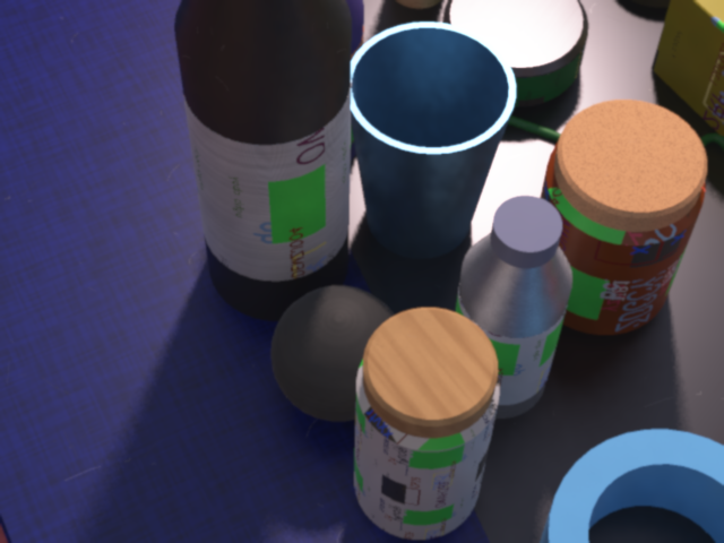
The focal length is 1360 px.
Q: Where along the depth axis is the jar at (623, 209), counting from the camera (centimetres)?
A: 62.7 centimetres.
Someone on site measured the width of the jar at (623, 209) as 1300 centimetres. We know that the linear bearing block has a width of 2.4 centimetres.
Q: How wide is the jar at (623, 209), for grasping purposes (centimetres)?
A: About 7.4 centimetres, going by the photo. Is 1300 centimetres a typo?
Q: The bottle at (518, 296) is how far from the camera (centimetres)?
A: 60.3 centimetres.
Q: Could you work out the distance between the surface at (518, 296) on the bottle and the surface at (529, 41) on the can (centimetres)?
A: 23.1 centimetres.
